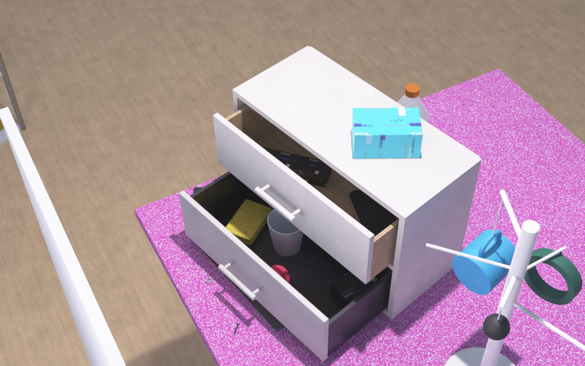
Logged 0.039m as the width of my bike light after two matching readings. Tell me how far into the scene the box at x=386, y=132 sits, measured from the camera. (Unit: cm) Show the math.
Real size ≈ 13.2 cm
Edges: (351, 132), (422, 132)
Apparent size = 422 − 351 = 71 px
Focal length ≈ 820 px
Depth = focal length × real size / apparent size = 820 × 13.2 / 71 = 152.5 cm
